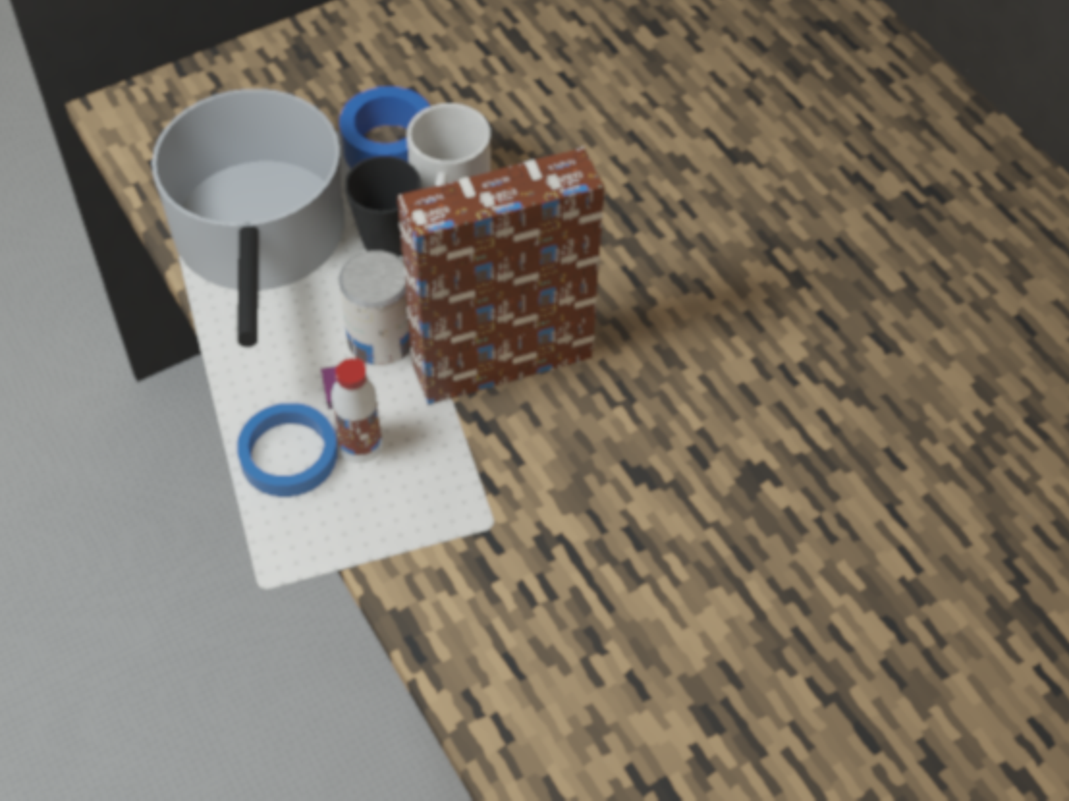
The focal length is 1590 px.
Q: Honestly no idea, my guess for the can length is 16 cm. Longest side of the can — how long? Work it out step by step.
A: Distance ≈ 165.1 cm
Opposite edges: (369, 251), (378, 365)
Apparent size = √((378 - 369)² + (365 - 251)²) = 114 px
Real size = distance · apparent size / focal length = 165.1 · 114 / 1590 = 11.8 cm
